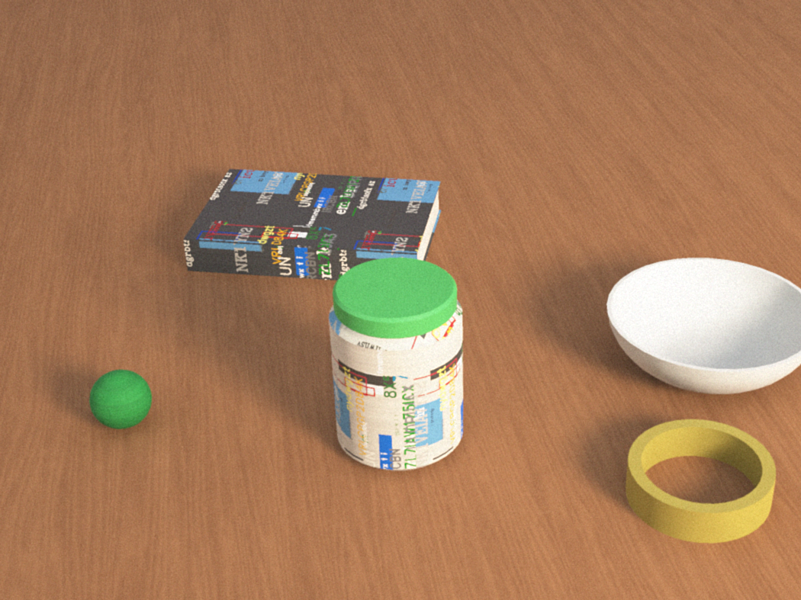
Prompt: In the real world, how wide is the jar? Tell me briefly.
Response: The width across the jar works out to 0.081 m.

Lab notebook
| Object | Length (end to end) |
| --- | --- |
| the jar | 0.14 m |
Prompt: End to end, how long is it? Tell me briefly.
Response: The longest visible dimension of the jar is 0.14 m.

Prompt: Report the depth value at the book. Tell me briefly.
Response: The camera is separated from the book by 1.074 m.

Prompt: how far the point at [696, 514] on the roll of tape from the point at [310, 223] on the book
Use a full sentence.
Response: From the point at [696, 514] on the roll of tape to the point at [310, 223] on the book it is 0.454 m.

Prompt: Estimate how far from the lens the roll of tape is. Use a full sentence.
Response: Relative to the camera, the roll of tape sits at a depth of 0.784 m.

